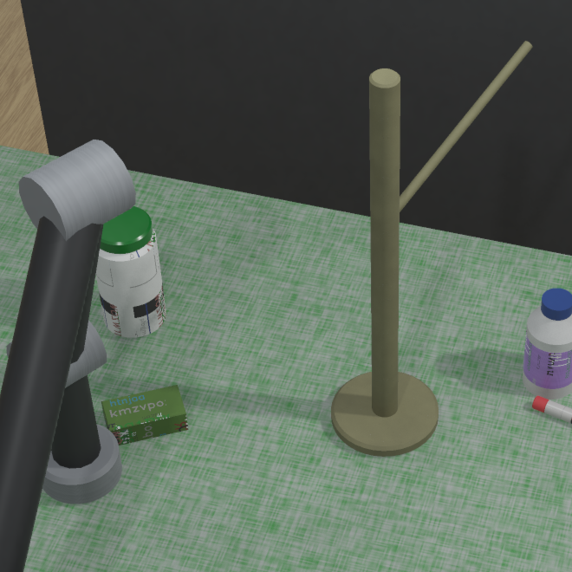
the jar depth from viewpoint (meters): 1.6
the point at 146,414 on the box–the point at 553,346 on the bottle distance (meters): 0.38
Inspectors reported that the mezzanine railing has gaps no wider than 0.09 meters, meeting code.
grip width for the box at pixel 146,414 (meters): 0.04
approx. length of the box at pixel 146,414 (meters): 0.07
